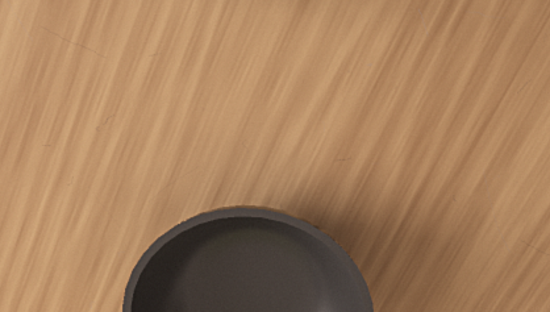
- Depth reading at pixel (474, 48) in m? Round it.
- Approximately 0.19 m.
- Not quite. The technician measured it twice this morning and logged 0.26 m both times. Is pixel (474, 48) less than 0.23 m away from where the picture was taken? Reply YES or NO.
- NO.
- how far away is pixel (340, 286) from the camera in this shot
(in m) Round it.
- Approximately 0.29 m.
